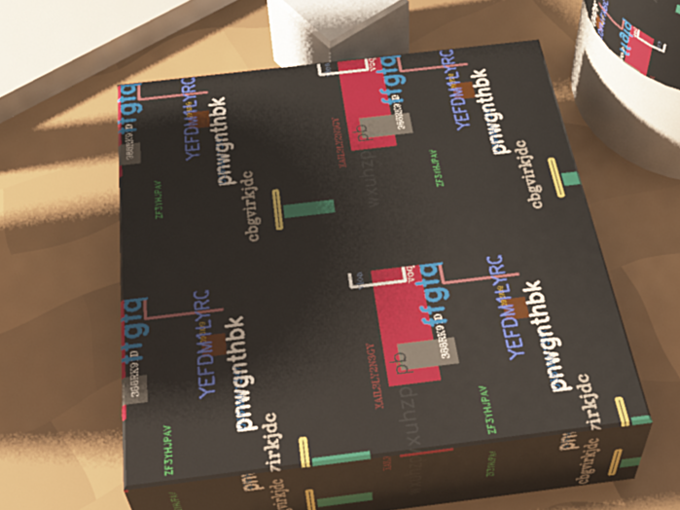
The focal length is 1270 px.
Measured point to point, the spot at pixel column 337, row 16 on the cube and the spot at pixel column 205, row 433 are 15.8 centimeters apart.
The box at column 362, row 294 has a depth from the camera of 35.3 centimeters.
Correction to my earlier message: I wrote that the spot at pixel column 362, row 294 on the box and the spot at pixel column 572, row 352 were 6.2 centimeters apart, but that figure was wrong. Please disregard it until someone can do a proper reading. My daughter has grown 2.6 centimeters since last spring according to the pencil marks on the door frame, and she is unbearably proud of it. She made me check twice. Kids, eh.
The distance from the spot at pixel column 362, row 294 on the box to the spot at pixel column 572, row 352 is 6 centimeters.
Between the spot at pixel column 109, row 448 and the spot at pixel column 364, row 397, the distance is 8.2 centimeters.
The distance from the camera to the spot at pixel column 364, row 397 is 33.4 centimeters.
